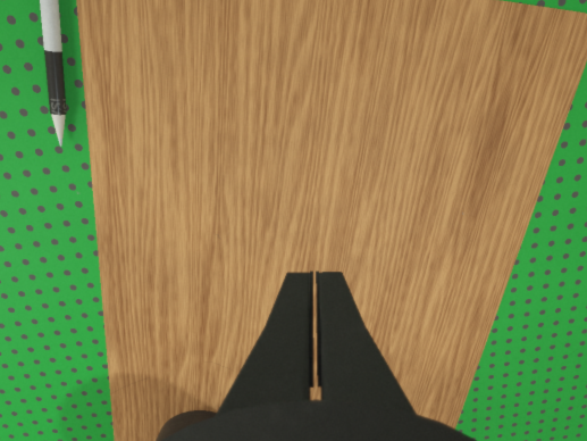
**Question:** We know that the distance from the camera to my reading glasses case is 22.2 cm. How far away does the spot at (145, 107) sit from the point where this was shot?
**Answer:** I'd estimate 23.5 cm.

